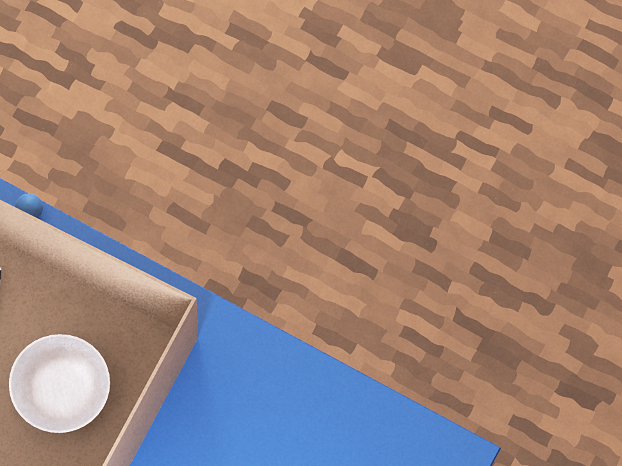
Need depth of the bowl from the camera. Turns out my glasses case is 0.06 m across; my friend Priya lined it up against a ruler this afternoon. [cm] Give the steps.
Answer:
Real size ≈ 13.9 cm
Edges: (9, 383), (109, 383)
Size in pixels = 109 - 9 = 100 px
Focal length ≈ 2700 px
Distance from the camera = focal length · real size / size in pixels = 2700 · 13.9 / 100 = 375.3 cm
